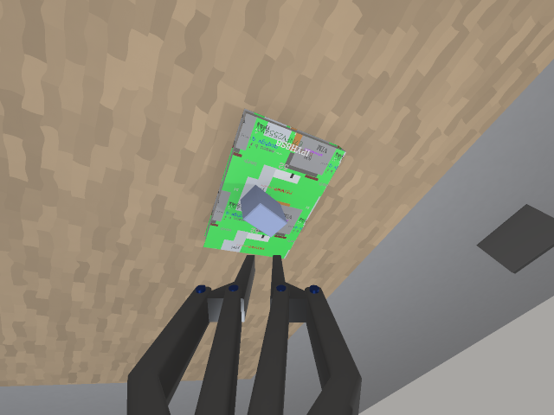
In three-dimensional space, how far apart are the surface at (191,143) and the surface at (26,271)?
around 0.345 m

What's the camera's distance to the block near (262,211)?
around 0.284 m

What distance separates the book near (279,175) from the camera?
around 0.317 m

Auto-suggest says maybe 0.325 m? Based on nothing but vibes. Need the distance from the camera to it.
around 0.317 m

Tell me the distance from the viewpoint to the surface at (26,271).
around 0.355 m

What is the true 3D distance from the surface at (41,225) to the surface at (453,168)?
around 1.695 m

